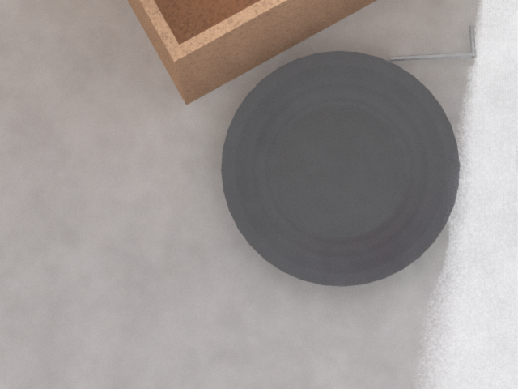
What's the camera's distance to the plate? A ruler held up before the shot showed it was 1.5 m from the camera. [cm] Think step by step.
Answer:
Depth = 150.0 cm (given)
No estimate is needed, so the answer is 150.0 cm.
